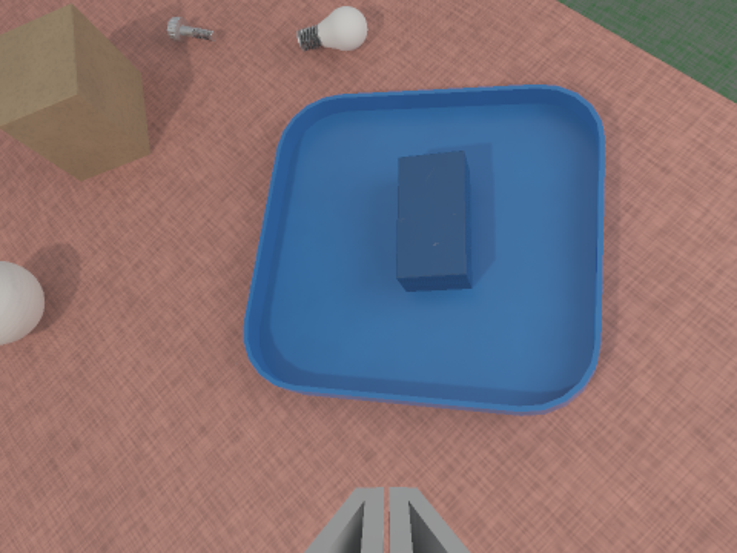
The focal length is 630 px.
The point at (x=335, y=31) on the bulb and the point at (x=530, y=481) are 33 centimetres apart.
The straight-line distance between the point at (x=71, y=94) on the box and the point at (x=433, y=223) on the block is 26 centimetres.
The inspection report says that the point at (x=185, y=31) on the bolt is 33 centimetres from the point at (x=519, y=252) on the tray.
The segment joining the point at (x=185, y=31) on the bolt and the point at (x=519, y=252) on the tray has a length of 33 centimetres.
